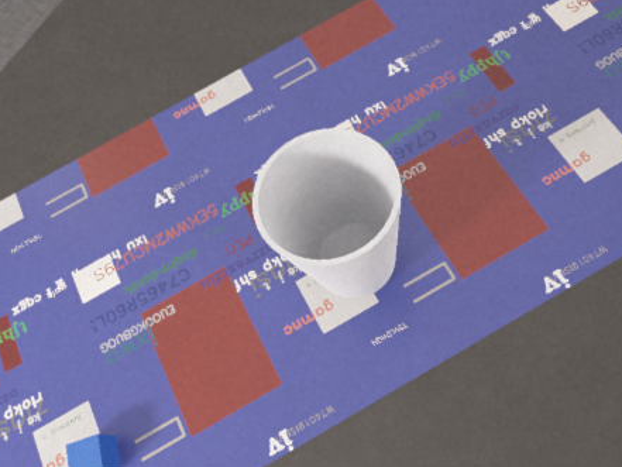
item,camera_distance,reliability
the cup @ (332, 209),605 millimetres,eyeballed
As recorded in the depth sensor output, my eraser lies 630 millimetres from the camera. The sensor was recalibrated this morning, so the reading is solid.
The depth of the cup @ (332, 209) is 378 millimetres.
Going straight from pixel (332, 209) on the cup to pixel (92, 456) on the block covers 210 millimetres.
